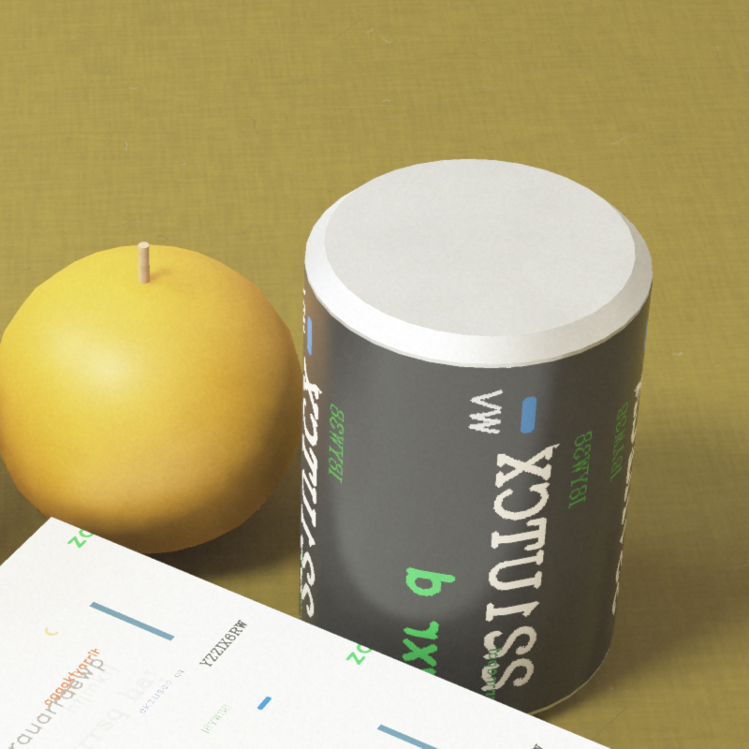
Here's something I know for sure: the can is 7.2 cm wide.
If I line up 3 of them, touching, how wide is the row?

21.6 cm

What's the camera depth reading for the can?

56.7 cm

